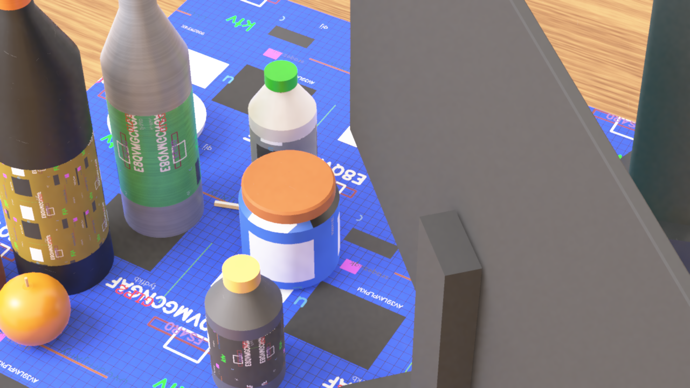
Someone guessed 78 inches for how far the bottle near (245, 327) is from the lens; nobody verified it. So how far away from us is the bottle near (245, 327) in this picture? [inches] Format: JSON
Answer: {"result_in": 43.5}
